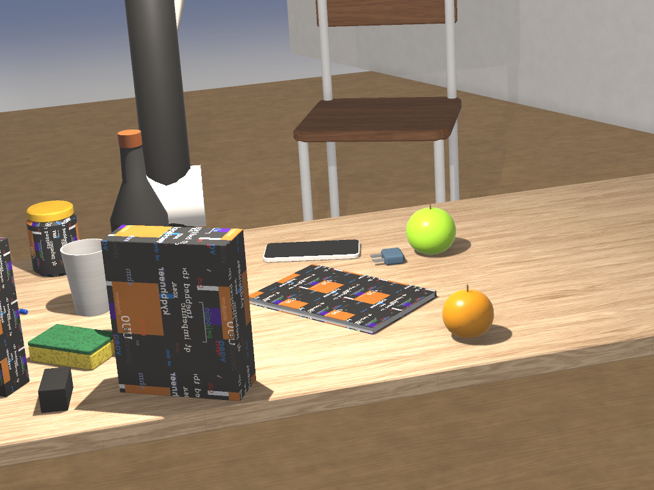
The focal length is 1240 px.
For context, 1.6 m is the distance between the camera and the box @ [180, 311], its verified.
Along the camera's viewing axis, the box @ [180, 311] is 1.6 m out.
